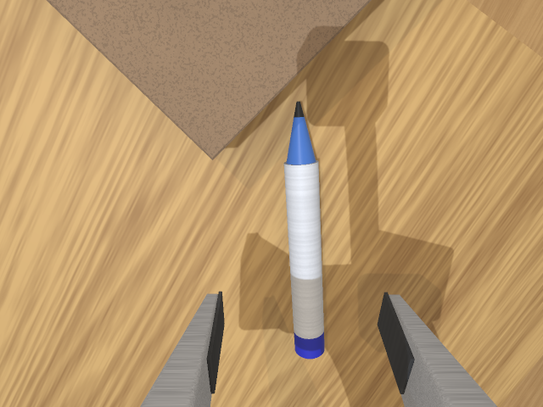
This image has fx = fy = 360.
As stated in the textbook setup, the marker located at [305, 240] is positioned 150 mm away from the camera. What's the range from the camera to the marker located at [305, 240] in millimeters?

That's given as 150 mm.

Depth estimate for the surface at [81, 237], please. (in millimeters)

155 mm.

